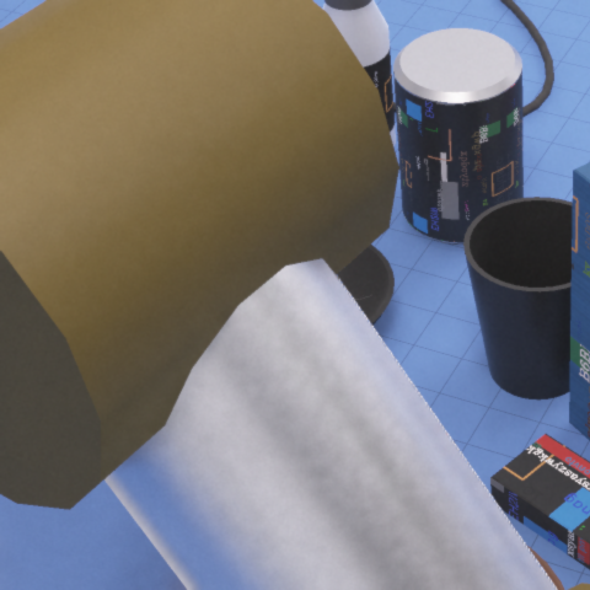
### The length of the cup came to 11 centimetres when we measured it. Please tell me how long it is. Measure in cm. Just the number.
11

